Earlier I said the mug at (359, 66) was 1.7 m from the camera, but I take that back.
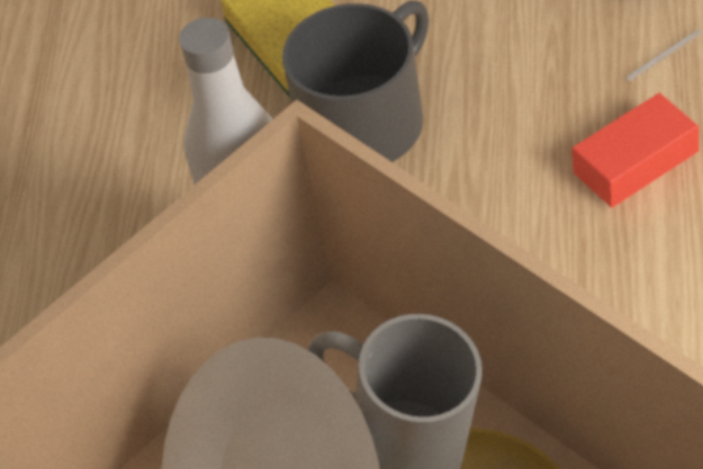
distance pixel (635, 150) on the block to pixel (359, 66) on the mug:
0.22 m
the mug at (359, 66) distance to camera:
1.54 m
